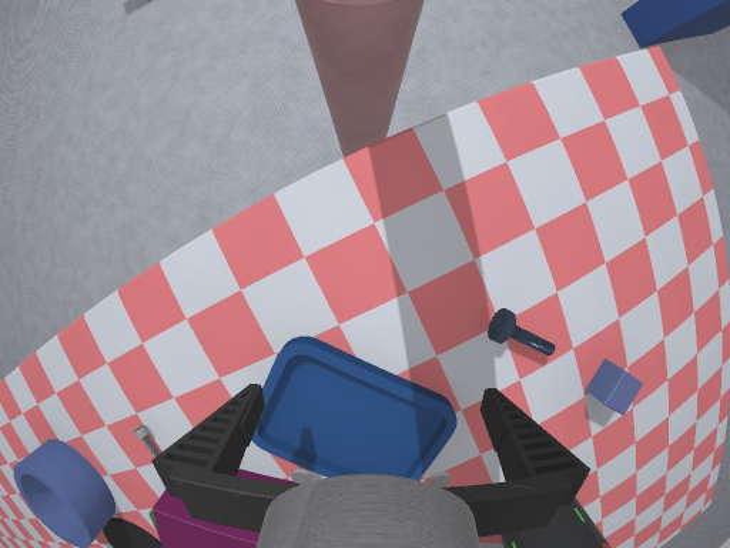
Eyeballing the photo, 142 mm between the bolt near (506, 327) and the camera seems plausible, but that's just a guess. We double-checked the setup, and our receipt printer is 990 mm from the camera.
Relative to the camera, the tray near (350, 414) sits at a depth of 199 mm.
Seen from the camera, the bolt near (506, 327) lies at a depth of 176 mm.
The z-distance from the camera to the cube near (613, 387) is 177 mm.
